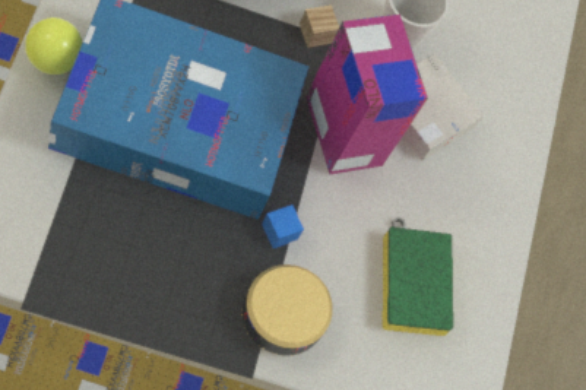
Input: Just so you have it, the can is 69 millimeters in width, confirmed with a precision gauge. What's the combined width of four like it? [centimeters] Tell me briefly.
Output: That would be 27.6 cm.
